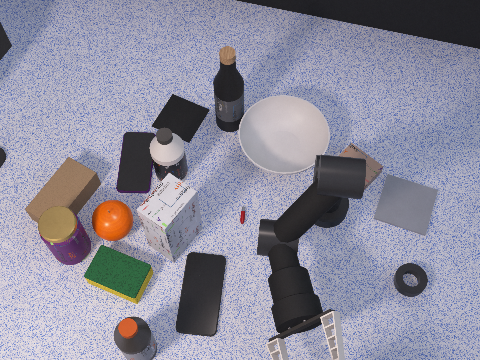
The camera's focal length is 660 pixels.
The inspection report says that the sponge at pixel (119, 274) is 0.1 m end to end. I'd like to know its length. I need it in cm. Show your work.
Real span = 10.0 cm, as given
No estimate is needed, so the answer is 10.0 cm.
